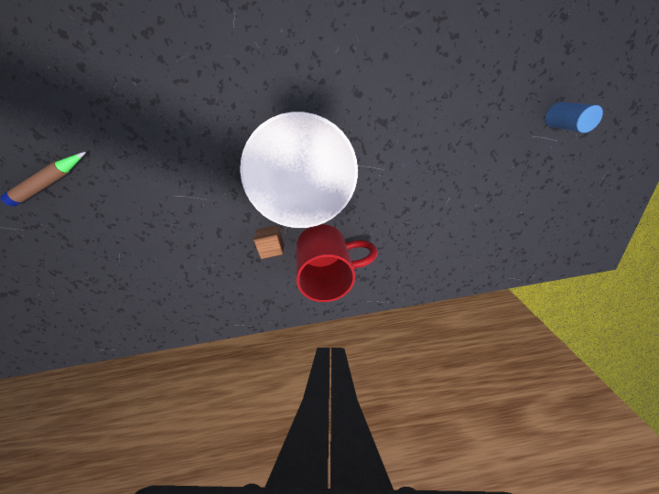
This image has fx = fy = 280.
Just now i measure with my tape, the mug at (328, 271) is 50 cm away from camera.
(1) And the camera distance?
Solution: The mug at (328, 271) sits 50 cm from the camera.
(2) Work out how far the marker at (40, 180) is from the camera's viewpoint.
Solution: The marker at (40, 180) has a depth from the camera of 37.8 cm.
